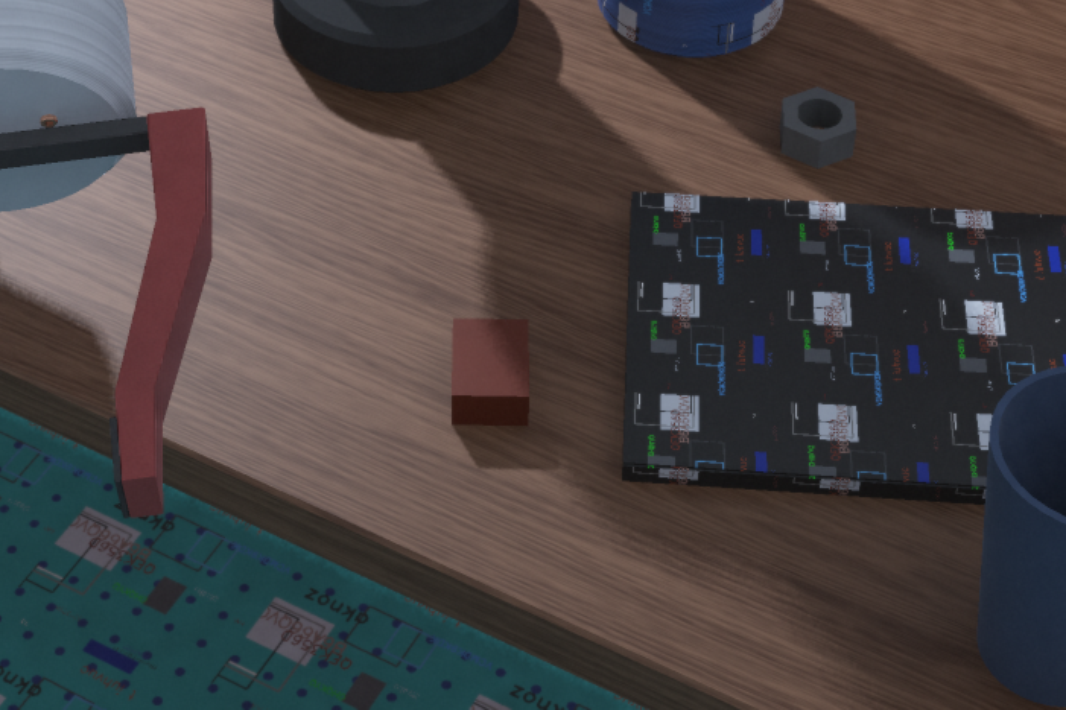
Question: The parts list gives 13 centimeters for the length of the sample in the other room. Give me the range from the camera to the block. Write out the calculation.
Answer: Physical size ≈ 3.1 cm
Edge pixels: (452, 371), (528, 371)
Size in pixels = 528 - 452 = 76 px
Focal length ≈ 2510 px
Depth = focal length * physical size / size in pixels = 2510 * 3.1 / 76 = 102.4 cm
